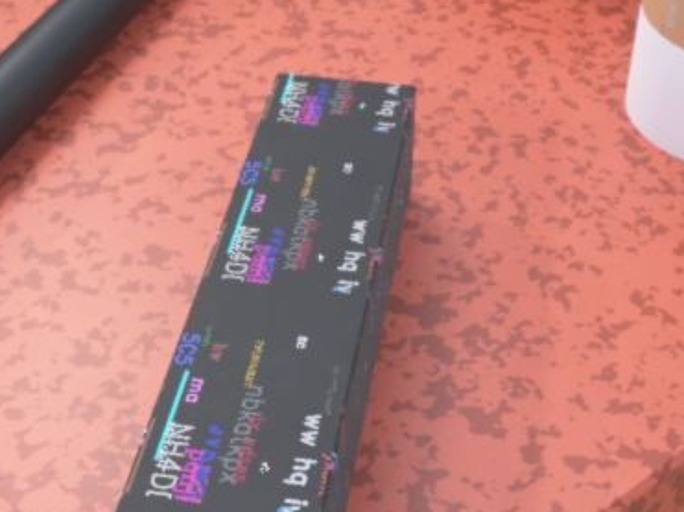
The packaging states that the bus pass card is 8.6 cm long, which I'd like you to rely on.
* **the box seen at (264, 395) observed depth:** 31.5 cm.
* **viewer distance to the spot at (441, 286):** 40.5 cm.
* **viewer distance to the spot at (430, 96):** 48.3 cm.
